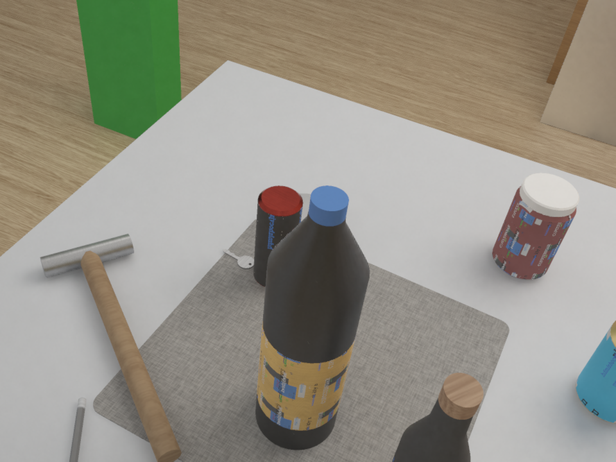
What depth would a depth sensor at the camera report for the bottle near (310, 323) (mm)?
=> ~559 mm
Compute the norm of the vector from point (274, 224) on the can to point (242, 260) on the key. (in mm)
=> ~128 mm
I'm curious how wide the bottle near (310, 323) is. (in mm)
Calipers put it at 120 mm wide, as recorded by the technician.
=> 120 mm
